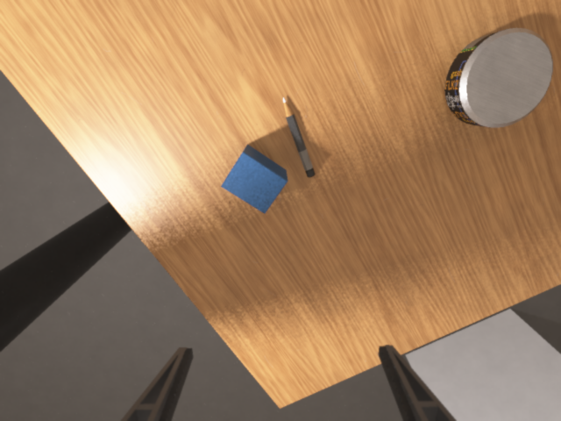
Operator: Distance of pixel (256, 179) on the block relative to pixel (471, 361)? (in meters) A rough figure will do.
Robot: The distance is about 1.21 m.
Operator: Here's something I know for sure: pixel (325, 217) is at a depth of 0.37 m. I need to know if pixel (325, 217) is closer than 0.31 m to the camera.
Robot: No
